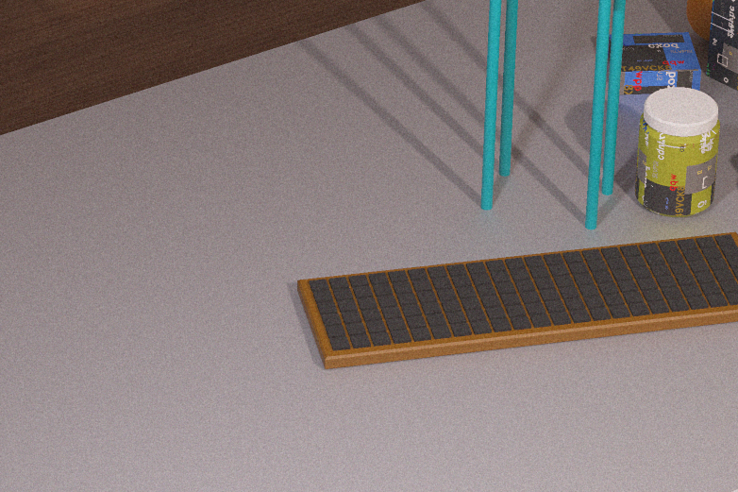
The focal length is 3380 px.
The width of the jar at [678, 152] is 0.08 m.
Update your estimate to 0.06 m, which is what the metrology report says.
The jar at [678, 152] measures 0.06 m across.
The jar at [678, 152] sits 2.58 m from the camera.
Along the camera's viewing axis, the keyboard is 2.49 m out.
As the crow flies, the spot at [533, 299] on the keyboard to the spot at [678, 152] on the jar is 0.18 m.
